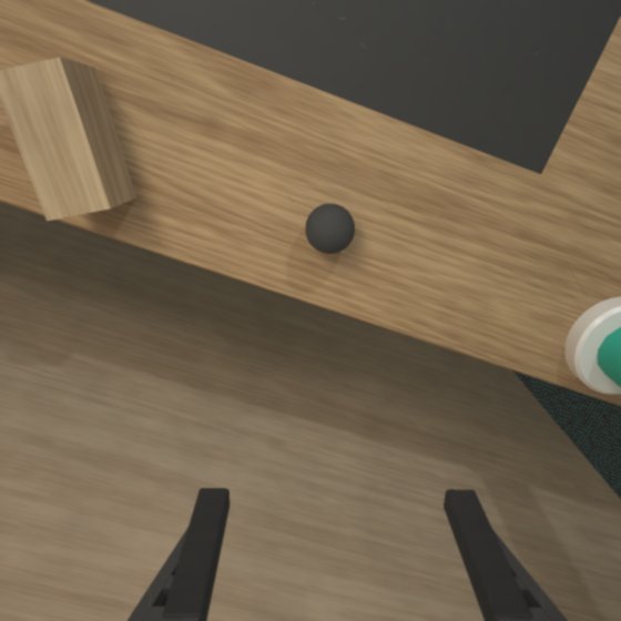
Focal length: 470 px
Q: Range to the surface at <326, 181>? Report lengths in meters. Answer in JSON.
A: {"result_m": 0.383}
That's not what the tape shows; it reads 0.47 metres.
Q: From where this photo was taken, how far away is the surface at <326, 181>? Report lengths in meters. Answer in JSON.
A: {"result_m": 0.47}
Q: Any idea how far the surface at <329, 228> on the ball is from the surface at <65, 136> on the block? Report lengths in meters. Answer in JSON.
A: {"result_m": 0.235}
